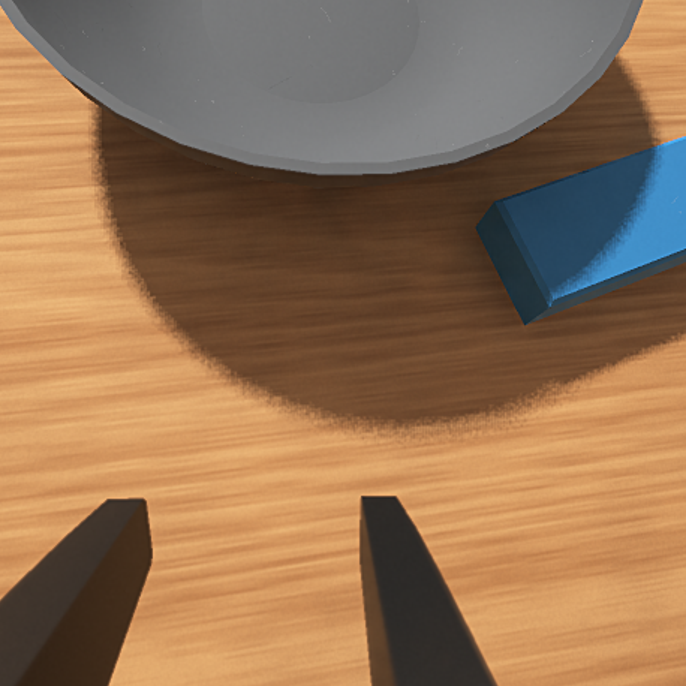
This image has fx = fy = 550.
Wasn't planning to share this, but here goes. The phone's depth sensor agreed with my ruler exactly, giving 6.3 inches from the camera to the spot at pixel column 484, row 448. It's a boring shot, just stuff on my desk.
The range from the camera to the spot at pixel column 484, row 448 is 6.3 inches.
